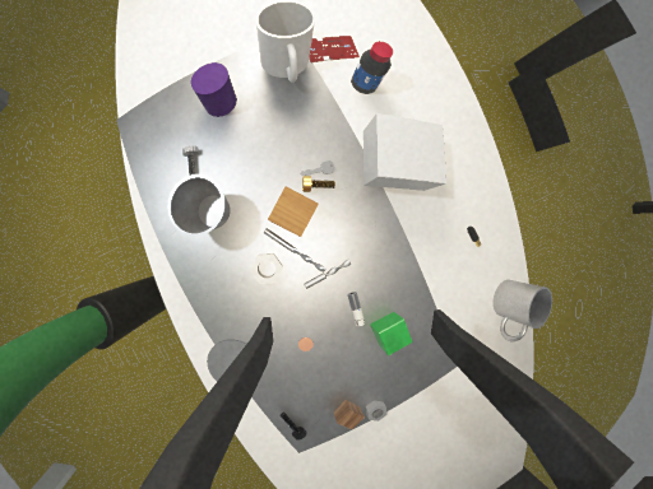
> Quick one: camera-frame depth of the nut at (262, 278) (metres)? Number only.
0.352
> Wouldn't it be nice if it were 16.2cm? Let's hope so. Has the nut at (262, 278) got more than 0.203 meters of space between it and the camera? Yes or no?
yes
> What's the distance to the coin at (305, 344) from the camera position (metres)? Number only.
0.382
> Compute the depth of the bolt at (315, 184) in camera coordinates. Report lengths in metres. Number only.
0.362
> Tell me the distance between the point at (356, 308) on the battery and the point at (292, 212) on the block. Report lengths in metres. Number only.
0.164
